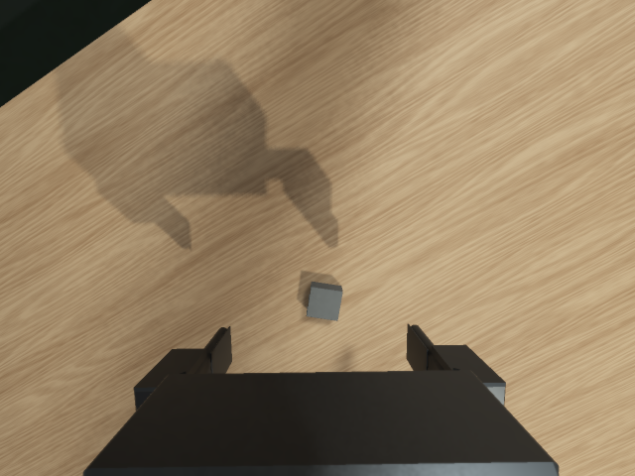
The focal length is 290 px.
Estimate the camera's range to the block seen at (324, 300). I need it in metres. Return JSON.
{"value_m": 0.224}
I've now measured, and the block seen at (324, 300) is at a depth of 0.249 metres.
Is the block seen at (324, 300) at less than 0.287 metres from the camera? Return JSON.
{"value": true}
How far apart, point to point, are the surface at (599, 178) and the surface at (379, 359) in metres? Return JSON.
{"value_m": 0.252}
